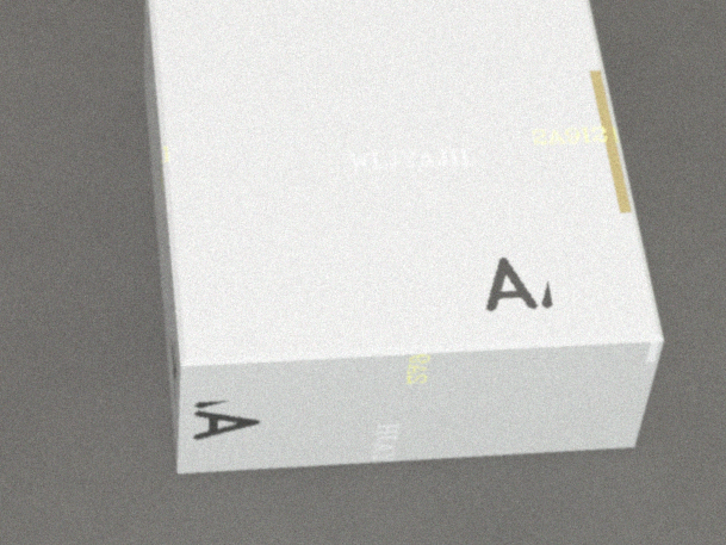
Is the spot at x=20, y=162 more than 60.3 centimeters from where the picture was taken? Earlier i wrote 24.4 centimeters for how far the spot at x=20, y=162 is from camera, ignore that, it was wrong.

no

